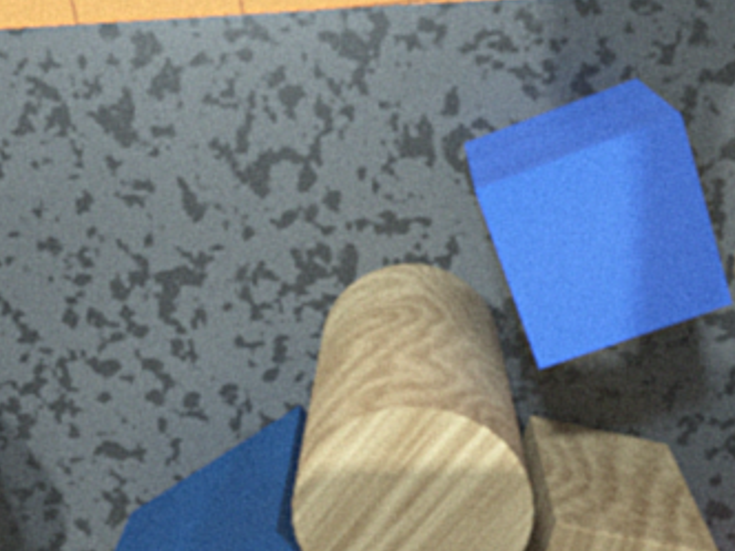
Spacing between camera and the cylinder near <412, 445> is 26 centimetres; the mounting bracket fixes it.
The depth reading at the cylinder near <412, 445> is 26 centimetres.
